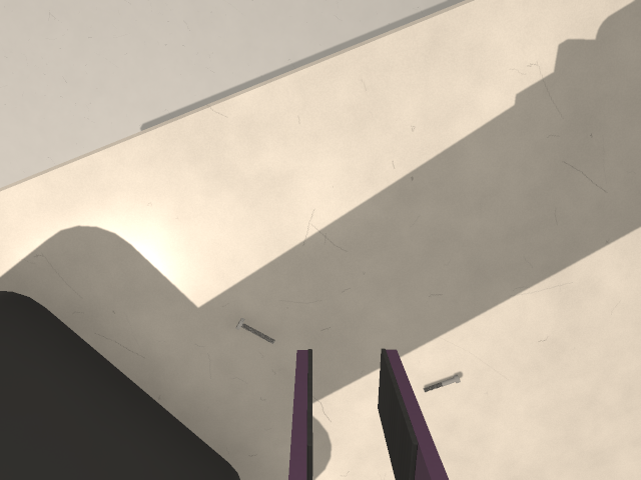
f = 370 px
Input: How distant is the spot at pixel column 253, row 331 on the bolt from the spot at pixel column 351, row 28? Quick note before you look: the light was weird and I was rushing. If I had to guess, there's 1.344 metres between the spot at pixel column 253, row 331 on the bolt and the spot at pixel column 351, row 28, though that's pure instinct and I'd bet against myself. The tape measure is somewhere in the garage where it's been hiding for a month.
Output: Approx. 1.026 metres.
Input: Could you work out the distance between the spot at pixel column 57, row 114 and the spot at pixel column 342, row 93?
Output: Approx. 1.184 metres.
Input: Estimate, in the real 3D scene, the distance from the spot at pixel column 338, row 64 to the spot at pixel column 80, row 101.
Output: Approx. 1.141 metres.
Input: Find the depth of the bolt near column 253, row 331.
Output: Approx. 0.216 metres.
